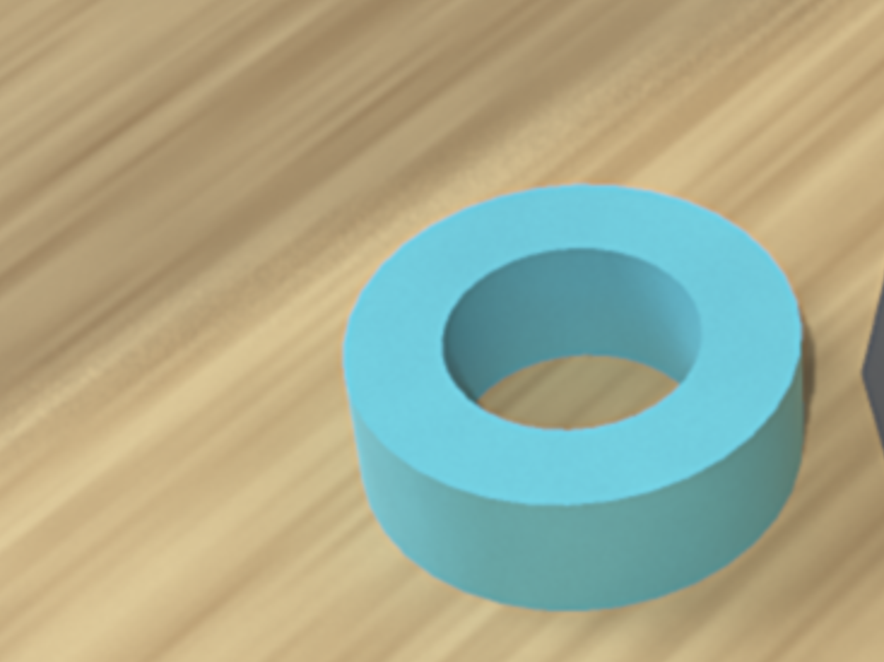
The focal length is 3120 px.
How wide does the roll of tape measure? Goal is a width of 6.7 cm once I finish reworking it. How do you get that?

Distance from the camera ≈ 37.5 cm
Edges: (349, 403), (802, 393)
Apparent span = √((802 - 349)² + (403 - 393)²) = 453 px
Physical span = distance from the camera · apparent span / focal length = 37.5 · 453 / 3120 = 5.4 cm
